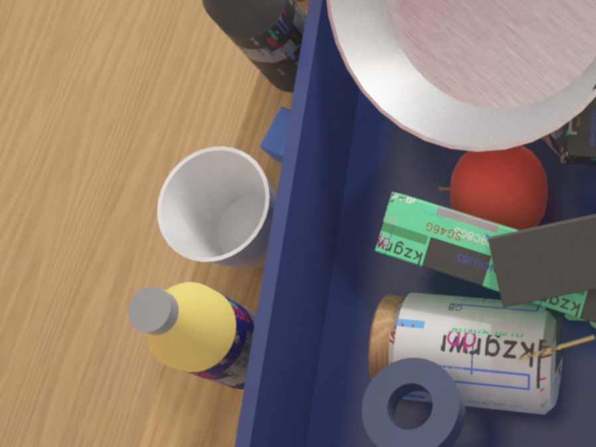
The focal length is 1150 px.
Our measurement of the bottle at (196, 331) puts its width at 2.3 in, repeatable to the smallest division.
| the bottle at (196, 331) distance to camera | 29.9 in |
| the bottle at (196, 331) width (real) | 2.3 in |
